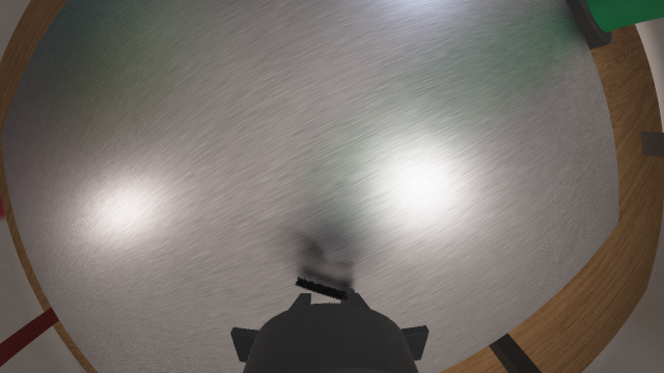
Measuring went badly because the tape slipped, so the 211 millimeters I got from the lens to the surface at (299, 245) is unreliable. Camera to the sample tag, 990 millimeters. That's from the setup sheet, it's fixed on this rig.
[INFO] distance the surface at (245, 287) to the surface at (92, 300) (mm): 270
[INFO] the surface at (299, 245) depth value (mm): 169
